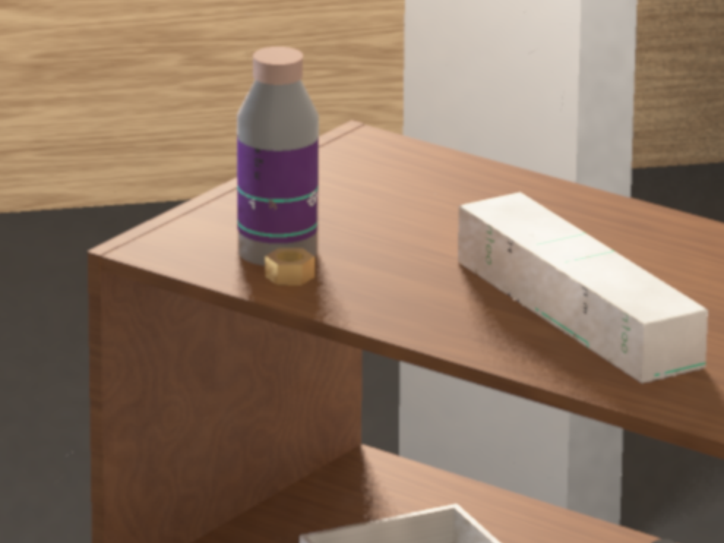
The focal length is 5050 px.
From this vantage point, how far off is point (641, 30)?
about 676 cm
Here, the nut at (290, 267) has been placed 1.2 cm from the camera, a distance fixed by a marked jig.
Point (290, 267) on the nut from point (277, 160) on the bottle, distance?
about 6 cm
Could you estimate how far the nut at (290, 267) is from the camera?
It looks closer to 304 cm, so I'd double-check that 1.2 cm.
